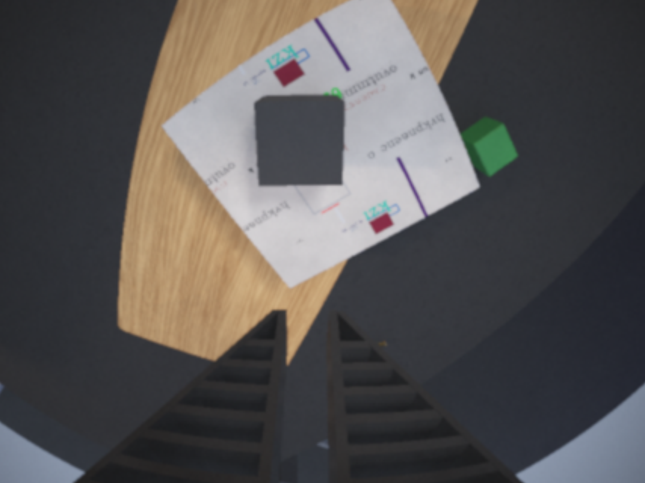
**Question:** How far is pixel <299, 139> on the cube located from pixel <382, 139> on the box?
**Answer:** about 7 cm

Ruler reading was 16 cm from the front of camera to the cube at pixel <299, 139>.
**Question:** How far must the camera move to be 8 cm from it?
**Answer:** 8 cm

